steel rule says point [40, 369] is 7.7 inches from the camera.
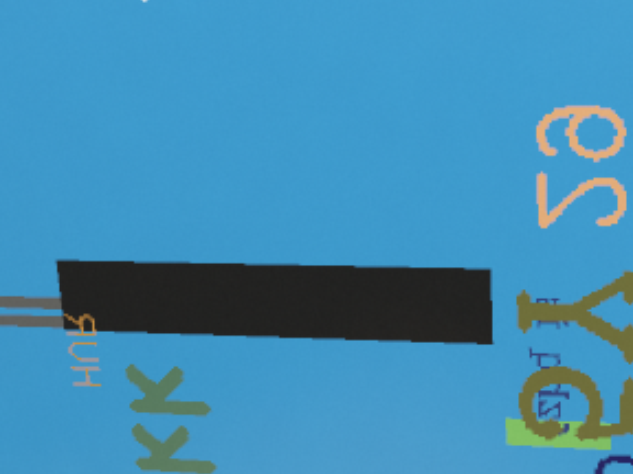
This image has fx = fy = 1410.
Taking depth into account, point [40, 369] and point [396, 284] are 2 inches apart.
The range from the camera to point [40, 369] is 7.7 inches.
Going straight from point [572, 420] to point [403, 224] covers 1.3 inches.
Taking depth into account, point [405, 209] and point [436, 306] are 0.5 inches apart.
